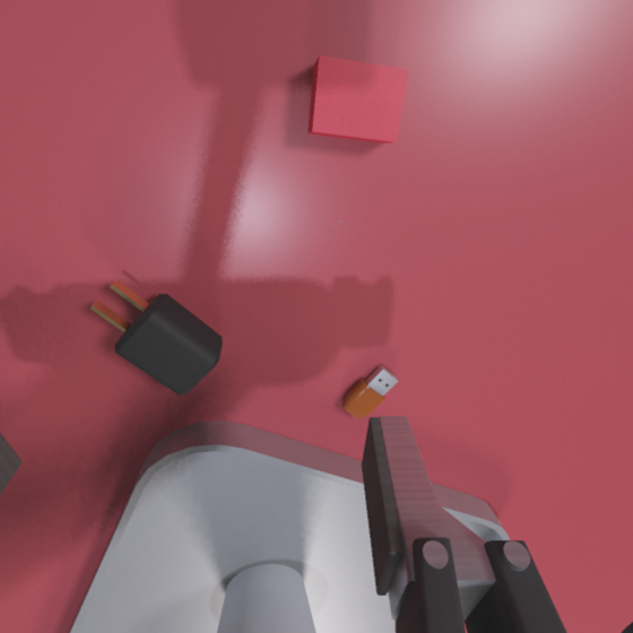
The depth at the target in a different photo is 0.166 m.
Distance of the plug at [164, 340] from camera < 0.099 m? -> No.
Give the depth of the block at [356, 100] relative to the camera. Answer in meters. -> 0.136
